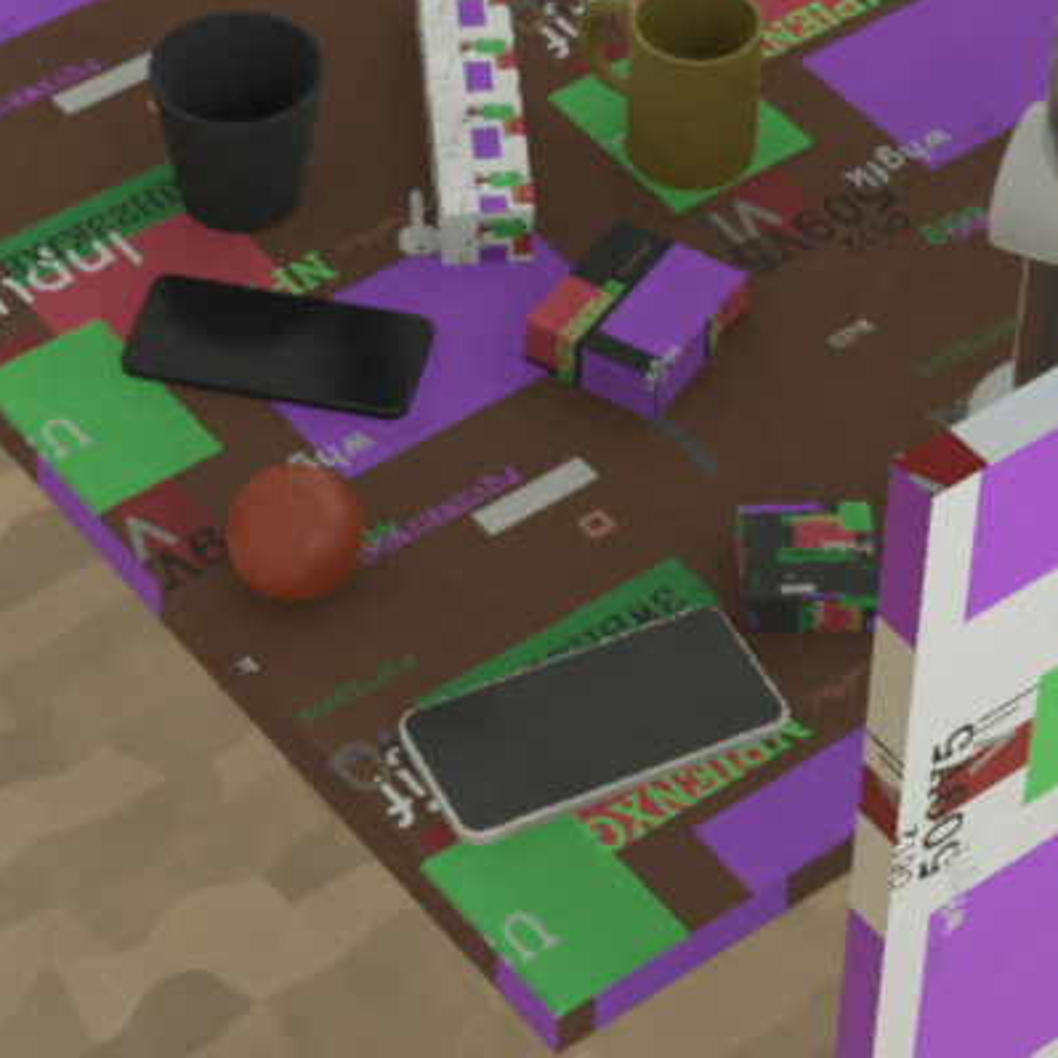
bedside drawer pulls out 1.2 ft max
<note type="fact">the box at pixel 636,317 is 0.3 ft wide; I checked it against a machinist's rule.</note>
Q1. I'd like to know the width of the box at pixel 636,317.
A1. 0.3 ft

